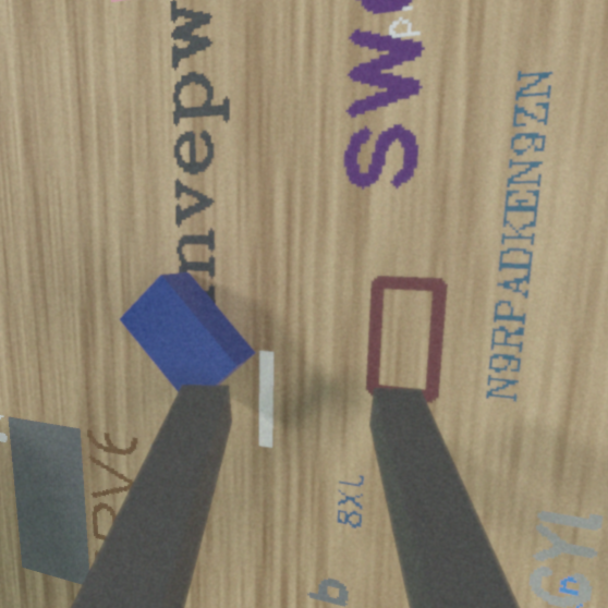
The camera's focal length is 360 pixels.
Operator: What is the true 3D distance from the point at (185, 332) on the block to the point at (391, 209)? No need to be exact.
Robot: 3in.
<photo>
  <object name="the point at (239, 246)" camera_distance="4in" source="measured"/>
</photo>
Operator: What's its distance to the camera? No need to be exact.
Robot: 4in.
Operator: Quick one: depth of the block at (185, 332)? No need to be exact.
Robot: 4in.
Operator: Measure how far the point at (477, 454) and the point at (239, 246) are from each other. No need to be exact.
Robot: 3in.
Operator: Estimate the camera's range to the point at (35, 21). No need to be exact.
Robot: 4in.
